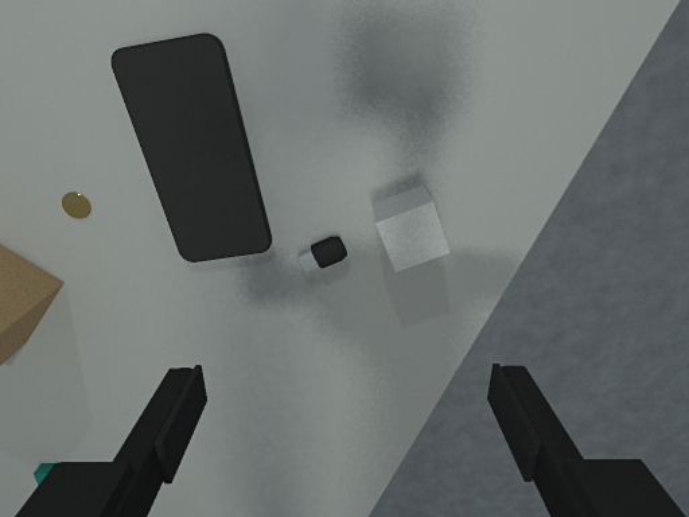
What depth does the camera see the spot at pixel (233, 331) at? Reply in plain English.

About 36.6 cm from the camera.

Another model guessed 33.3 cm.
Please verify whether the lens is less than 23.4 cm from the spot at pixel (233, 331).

Nope

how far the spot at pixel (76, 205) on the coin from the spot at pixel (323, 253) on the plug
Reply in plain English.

Estimated: 19.1 cm.

